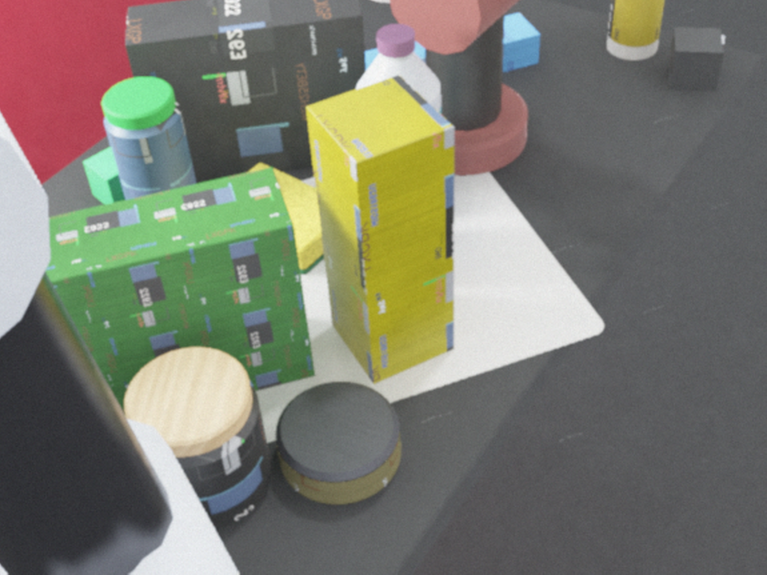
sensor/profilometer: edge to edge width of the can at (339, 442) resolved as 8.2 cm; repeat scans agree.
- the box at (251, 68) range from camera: 89 cm
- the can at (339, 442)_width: 8.2 cm
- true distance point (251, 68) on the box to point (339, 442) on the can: 35.3 cm
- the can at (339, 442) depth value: 69.4 cm
